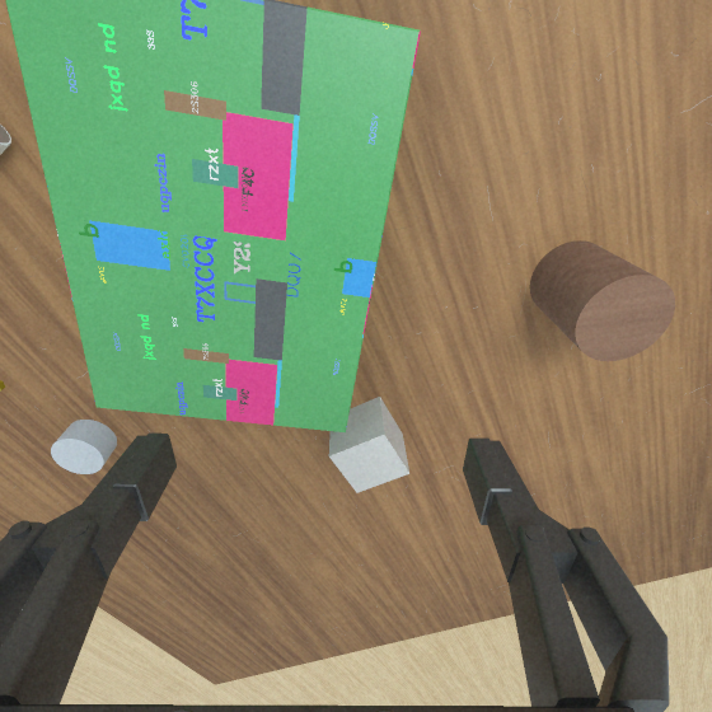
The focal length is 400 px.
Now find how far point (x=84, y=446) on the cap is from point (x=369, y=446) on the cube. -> 0.231 m
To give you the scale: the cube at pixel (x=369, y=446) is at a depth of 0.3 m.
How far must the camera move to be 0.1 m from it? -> 0.2 m
